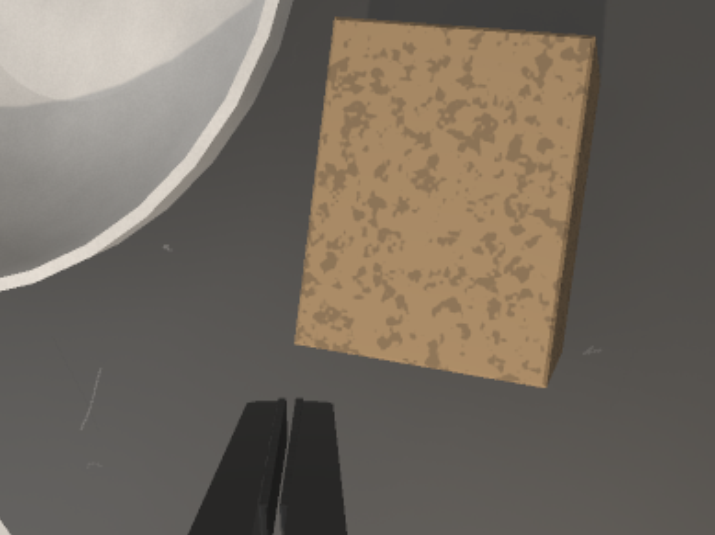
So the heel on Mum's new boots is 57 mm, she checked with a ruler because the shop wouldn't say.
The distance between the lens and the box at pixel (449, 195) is 184 mm.
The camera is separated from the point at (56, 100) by 270 mm.
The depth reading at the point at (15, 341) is 282 mm.
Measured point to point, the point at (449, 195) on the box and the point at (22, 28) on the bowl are 161 mm apart.
